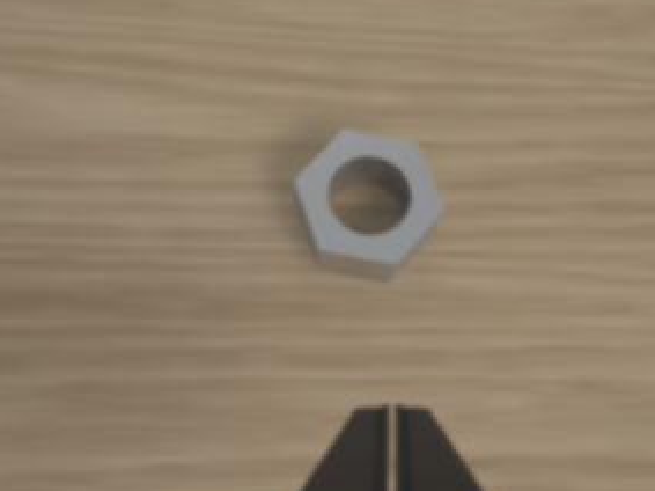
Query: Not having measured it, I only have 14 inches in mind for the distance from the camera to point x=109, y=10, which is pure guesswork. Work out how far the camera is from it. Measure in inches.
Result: 11.4 inches or so.
